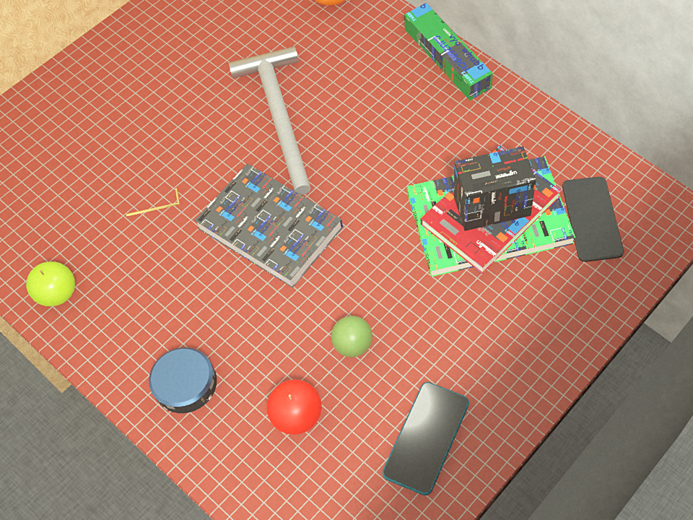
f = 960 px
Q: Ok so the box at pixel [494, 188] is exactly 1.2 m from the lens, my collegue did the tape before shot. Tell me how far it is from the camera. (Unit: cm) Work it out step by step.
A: Distance ~ 120.0 cm (your figure)
Answer: 120.0 cm
